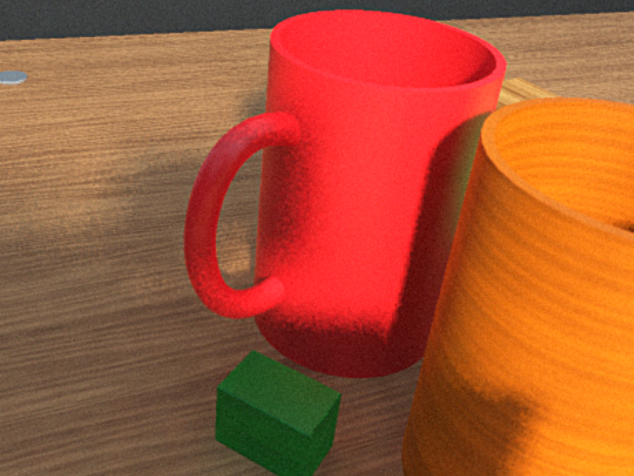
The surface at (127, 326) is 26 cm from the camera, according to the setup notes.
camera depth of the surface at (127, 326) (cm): 26
